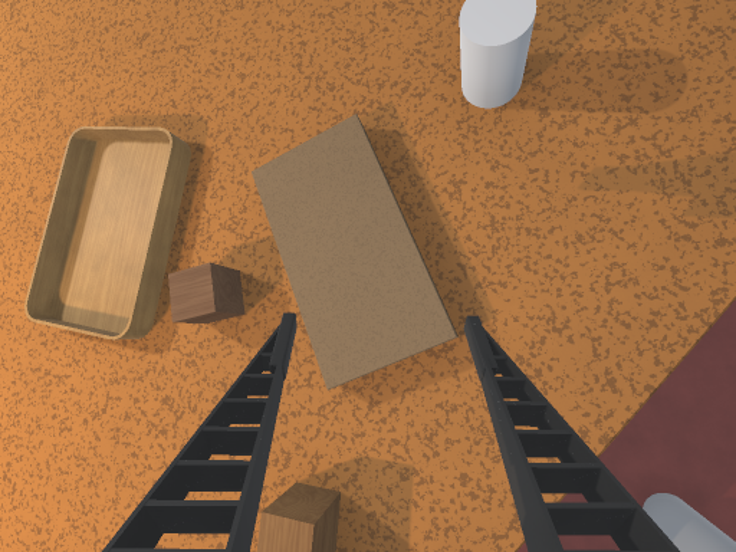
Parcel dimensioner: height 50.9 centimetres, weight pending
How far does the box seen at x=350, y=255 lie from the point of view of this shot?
About 28.7 centimetres
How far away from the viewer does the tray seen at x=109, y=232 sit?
About 38.1 centimetres
